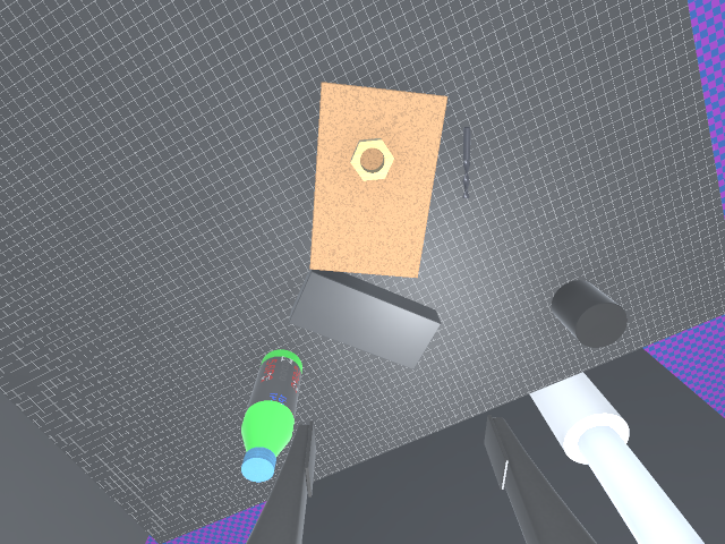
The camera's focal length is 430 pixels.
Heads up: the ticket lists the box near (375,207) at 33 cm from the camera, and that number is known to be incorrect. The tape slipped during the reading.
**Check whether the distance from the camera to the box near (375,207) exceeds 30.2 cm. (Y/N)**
Y.

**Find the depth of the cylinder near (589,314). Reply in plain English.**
Depth: 46.1 cm.

